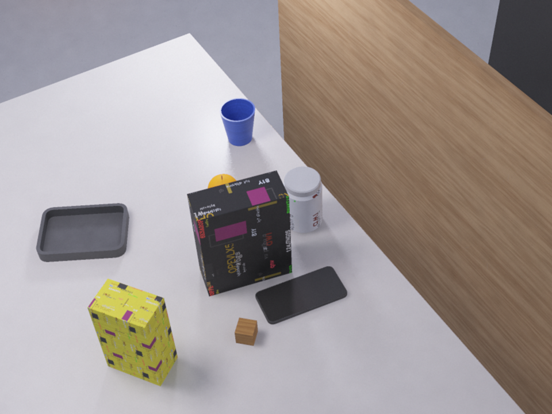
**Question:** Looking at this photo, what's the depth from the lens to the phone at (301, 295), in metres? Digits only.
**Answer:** 1.47

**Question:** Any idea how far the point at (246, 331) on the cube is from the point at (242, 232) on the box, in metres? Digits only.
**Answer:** 0.17

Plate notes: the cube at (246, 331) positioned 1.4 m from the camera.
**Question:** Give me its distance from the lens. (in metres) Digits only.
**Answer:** 1.4

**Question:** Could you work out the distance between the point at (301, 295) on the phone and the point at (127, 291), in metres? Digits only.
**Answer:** 0.33

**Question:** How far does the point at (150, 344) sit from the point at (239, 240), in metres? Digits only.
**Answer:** 0.23

